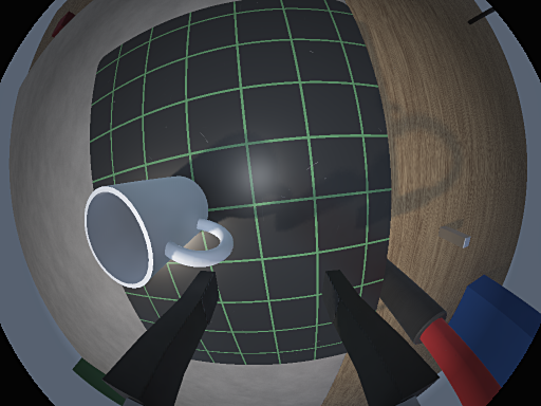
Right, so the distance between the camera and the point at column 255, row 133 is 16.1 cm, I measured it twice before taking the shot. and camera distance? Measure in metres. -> 0.161
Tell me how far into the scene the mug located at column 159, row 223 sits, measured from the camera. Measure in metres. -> 0.09
